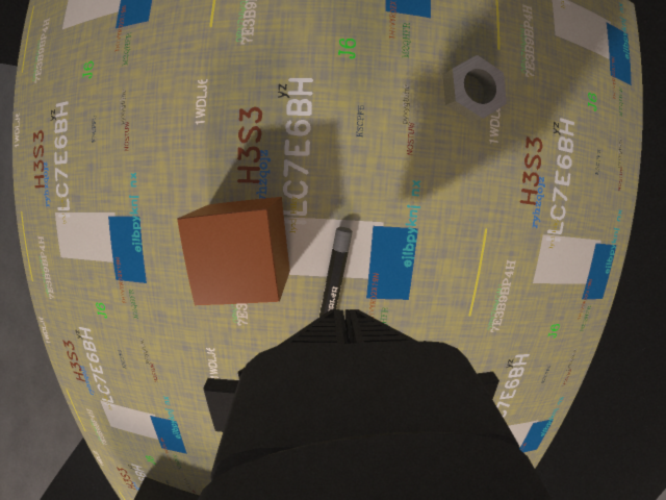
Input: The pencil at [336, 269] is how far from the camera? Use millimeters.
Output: 191
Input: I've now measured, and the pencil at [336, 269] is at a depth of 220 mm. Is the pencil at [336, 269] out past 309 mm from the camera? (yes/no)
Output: no
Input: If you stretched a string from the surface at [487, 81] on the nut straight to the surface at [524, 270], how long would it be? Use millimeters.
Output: 145
